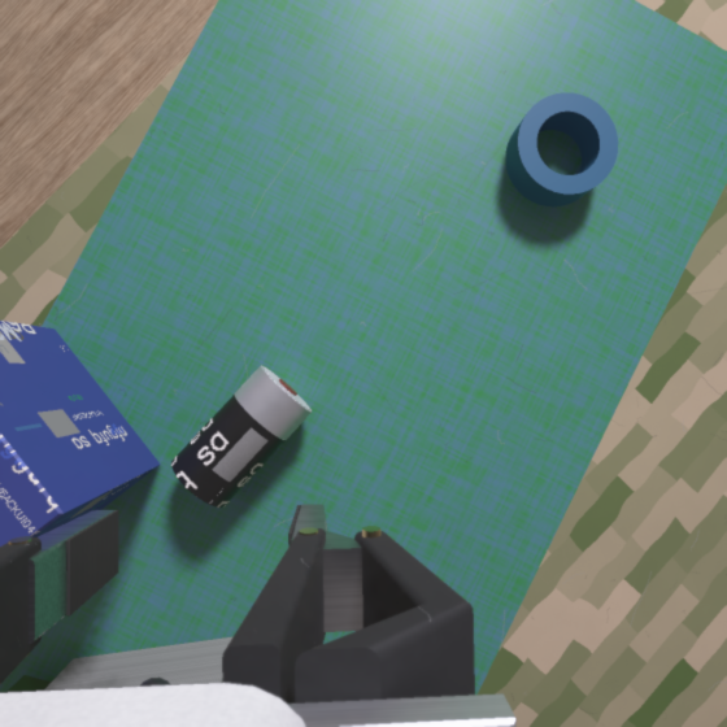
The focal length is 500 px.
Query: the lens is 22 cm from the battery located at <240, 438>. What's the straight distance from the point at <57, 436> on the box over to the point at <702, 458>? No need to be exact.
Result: around 30 cm
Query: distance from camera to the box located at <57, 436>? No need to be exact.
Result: around 19 cm
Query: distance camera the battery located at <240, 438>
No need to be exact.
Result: 22 cm
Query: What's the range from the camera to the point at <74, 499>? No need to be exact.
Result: around 17 cm
